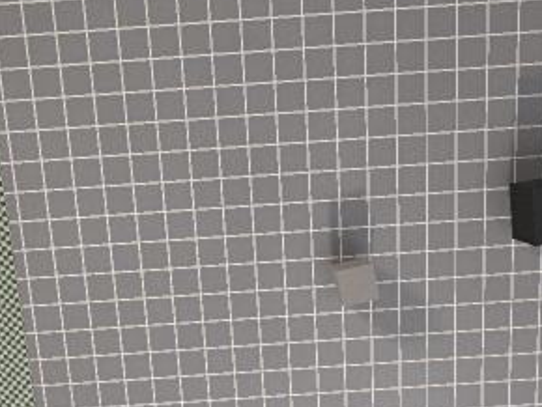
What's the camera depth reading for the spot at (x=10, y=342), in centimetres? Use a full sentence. The distance from the camera to the spot at (x=10, y=342) is 122.6 centimeters.
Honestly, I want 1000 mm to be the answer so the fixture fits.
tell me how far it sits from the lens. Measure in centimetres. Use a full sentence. In camera coordinates, the spot at (x=10, y=342) has a depth of 122.6 centimeters.
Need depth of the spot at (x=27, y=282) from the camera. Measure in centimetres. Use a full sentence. The distance from the camera to the spot at (x=27, y=282) is 39.4 centimeters.
